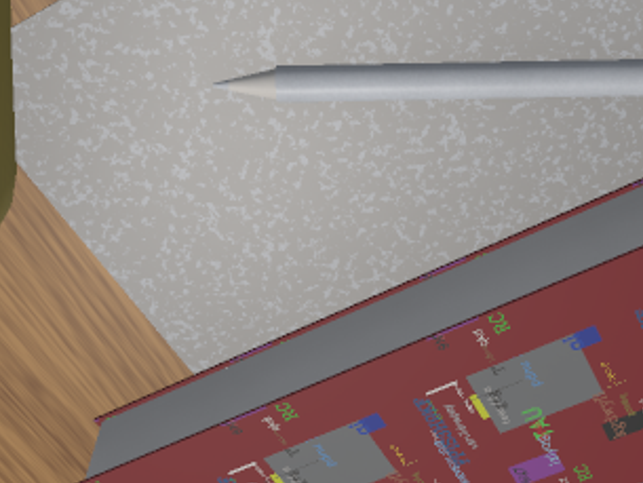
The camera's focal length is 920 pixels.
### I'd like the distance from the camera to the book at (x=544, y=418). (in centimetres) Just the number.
23.5

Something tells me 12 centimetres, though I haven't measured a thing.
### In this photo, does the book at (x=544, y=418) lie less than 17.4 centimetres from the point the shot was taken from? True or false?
false

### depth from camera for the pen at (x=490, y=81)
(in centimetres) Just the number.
20.5

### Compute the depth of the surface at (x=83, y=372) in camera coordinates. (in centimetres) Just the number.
26.4

